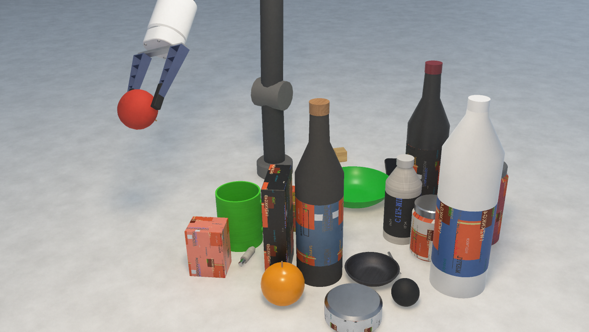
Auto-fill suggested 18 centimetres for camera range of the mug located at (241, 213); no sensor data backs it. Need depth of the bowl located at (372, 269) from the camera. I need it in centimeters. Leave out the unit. 96.6
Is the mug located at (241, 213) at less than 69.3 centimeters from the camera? no
